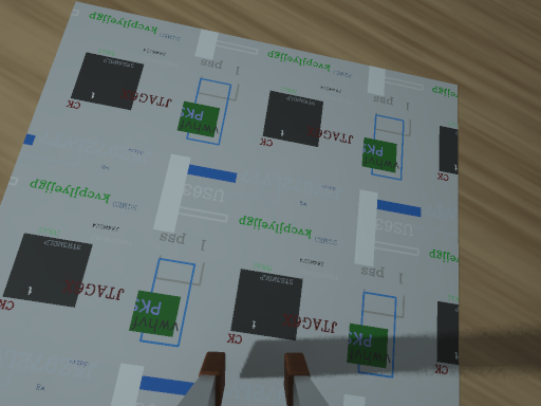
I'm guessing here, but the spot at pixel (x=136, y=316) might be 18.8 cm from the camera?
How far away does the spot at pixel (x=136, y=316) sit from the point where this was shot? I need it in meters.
0.169 meters
